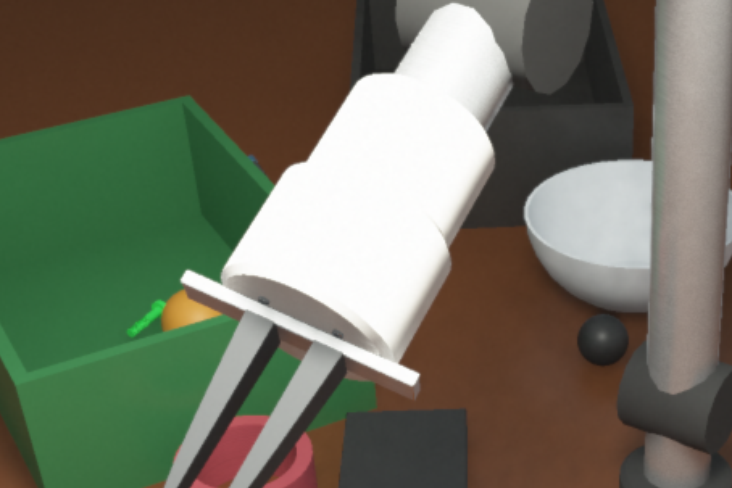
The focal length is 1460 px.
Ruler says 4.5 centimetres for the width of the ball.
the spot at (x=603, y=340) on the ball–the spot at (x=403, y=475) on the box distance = 24.2 centimetres
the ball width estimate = 4.5 centimetres
